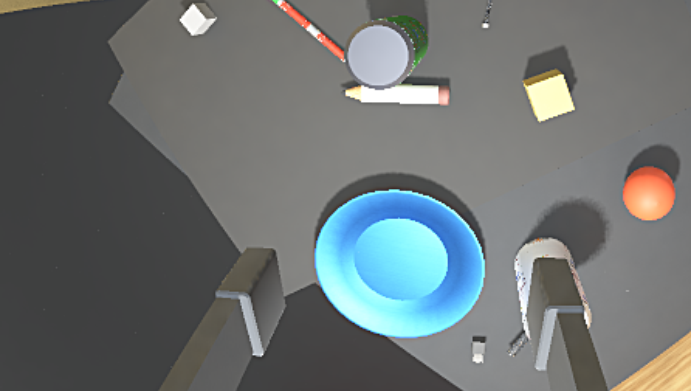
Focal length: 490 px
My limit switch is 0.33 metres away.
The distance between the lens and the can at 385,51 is 0.345 metres.
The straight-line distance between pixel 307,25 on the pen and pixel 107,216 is 1.237 metres.
